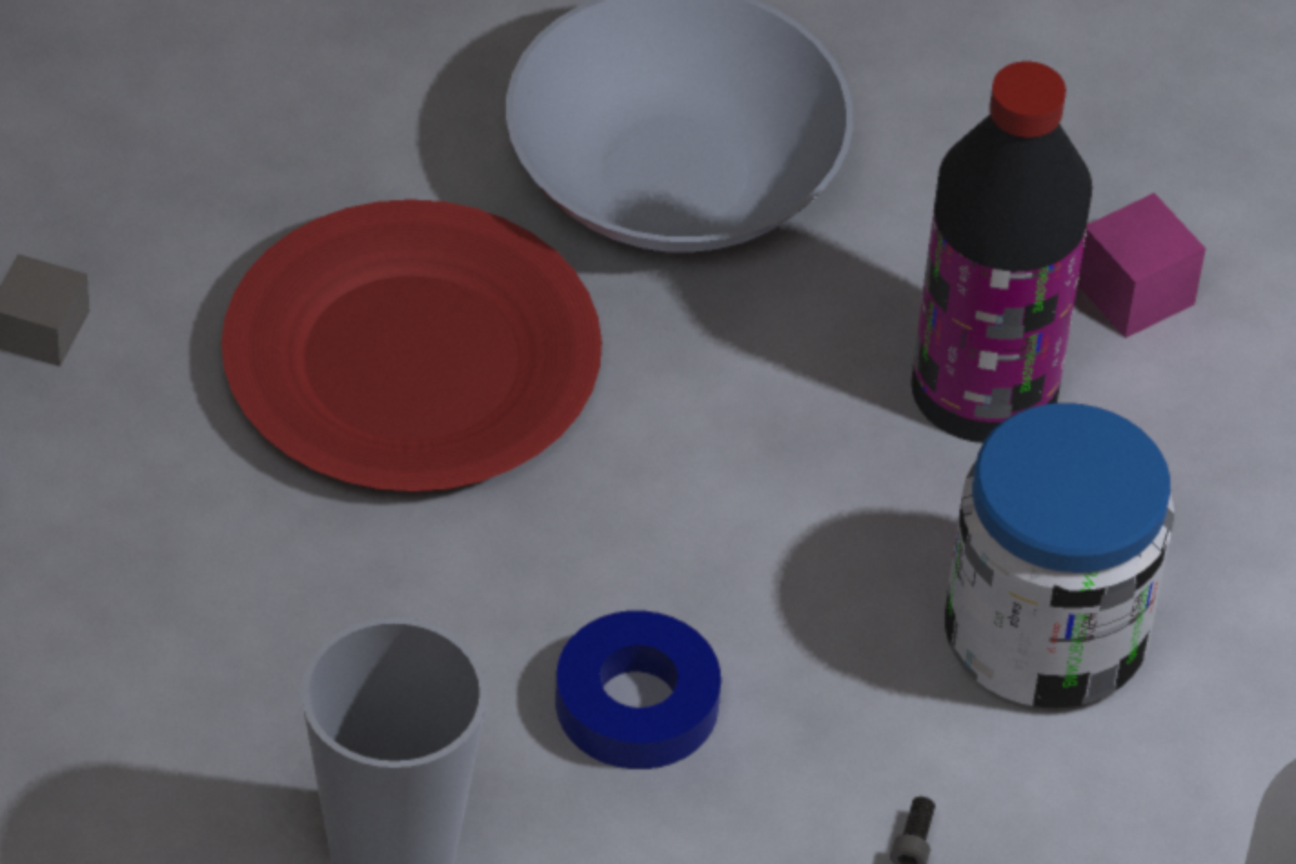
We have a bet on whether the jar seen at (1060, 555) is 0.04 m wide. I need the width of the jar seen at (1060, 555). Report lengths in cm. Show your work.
Depth ≈ 212.7 cm
Edge pixels: (956, 534), (1163, 575)
Apparent size = √((1163 − 956)² + (575 − 534)²) = 211 px
Focal length ≈ 5260 px
True size = depth × apparent size ÷ focal length = 212.7 × 211 ÷ 5260 = 8.5 cm
